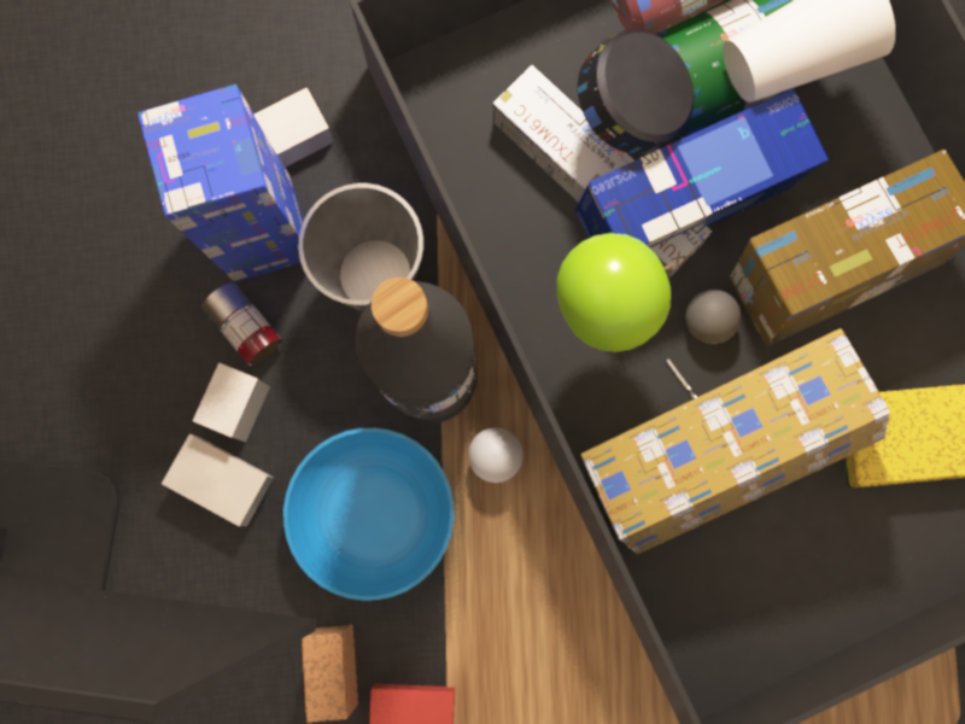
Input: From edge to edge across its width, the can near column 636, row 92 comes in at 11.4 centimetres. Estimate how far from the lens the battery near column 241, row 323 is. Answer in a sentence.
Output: The battery near column 241, row 323 is at a depth of 114.6 centimetres.
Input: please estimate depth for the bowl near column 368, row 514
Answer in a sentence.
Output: Measured from the camera, the bowl near column 368, row 514 is 115.4 centimetres away.
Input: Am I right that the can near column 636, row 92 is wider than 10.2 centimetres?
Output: yes
